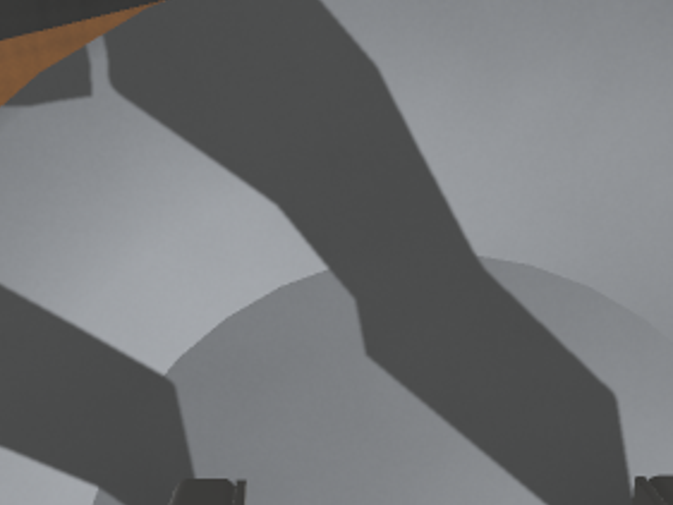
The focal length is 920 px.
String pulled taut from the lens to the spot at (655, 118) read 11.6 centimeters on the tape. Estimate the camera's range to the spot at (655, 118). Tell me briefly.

11.6 centimeters.

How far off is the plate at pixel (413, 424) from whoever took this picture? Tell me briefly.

12.3 centimeters from the camera.

